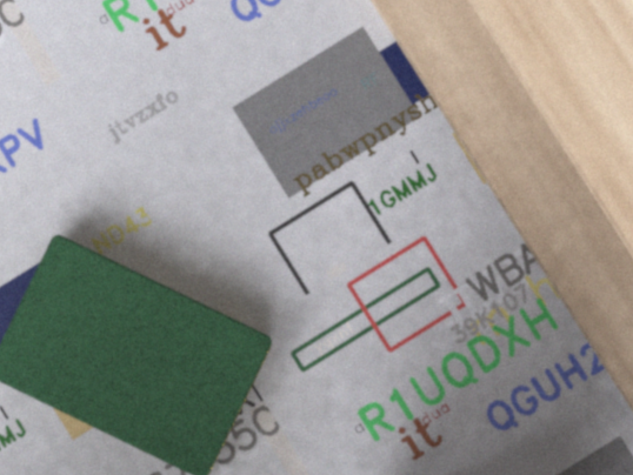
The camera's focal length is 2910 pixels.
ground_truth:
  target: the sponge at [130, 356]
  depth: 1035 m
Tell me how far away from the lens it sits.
About 1035mm, going by the photo. Is 1035 m a typo?
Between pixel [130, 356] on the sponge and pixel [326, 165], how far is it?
106mm
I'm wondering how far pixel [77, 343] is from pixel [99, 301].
17mm
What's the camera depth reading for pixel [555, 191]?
1065mm
